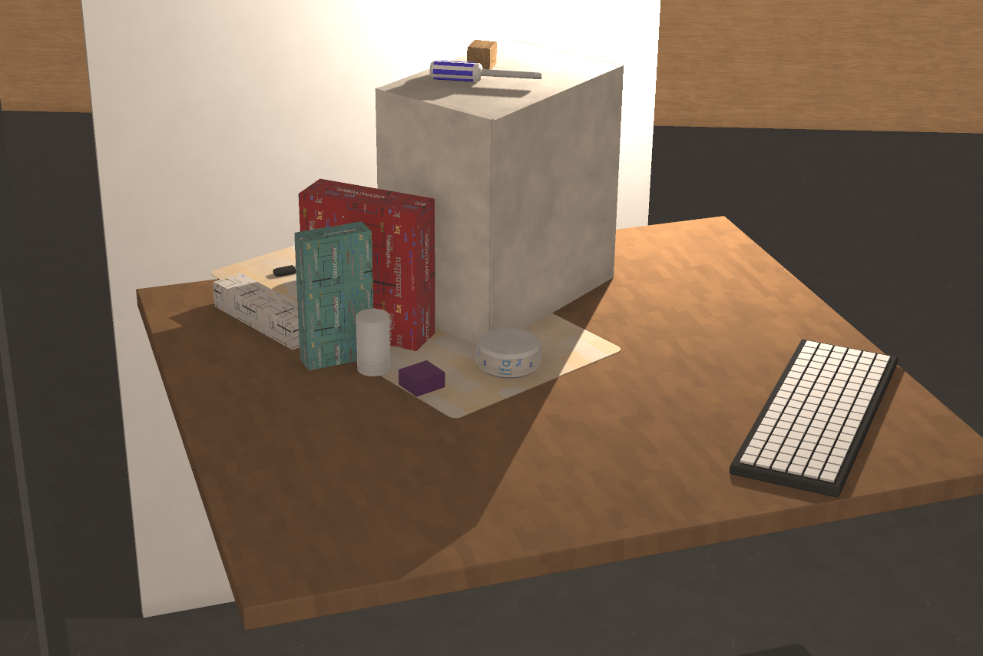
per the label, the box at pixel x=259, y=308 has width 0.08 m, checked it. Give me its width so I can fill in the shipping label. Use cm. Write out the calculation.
Actual size ~ 8.0 cm (from the question)
So the width is 8.0 cm.
